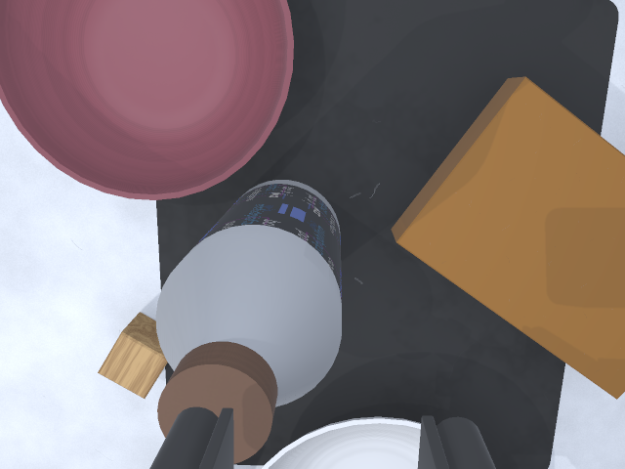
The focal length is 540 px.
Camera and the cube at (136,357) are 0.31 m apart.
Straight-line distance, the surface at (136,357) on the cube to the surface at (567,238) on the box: 0.246 m.
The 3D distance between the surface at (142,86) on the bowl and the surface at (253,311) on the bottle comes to 0.184 m.
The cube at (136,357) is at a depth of 0.31 m.
